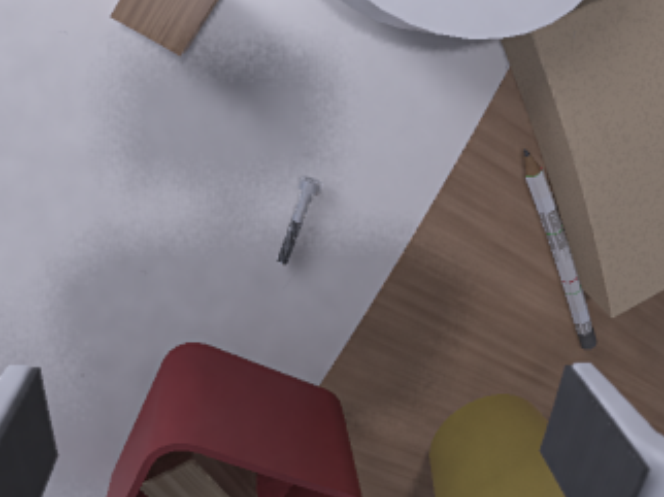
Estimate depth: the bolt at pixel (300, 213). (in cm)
Around 24 centimetres.
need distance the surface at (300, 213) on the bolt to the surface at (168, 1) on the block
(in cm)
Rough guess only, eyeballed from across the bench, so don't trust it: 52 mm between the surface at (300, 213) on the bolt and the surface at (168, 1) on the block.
Around 9.6 centimetres.
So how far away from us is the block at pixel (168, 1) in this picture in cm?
Around 18.4 centimetres.
